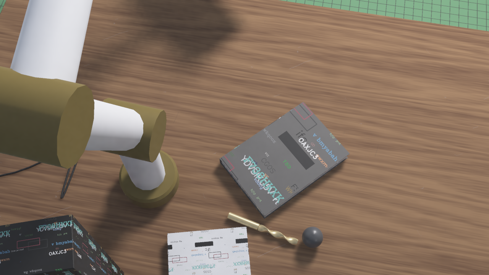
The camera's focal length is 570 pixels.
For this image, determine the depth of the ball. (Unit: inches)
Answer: 33.9 inches.
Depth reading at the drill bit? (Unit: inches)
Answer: 35.1 inches.
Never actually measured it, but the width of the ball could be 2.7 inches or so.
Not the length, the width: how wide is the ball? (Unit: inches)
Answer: 1.2 inches.
